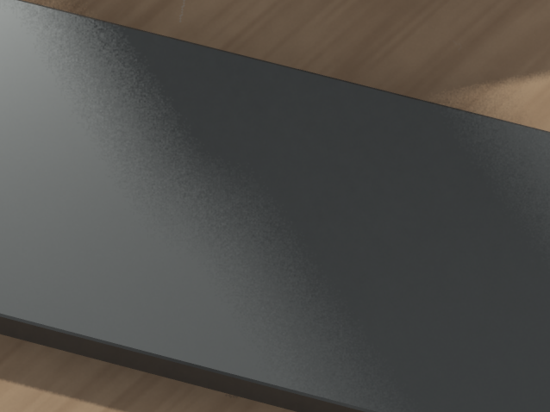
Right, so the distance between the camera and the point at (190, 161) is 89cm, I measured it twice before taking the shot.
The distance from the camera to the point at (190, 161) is 89cm.
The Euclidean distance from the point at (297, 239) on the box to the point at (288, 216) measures 0.9cm.
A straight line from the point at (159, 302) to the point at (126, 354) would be 2.1cm long.
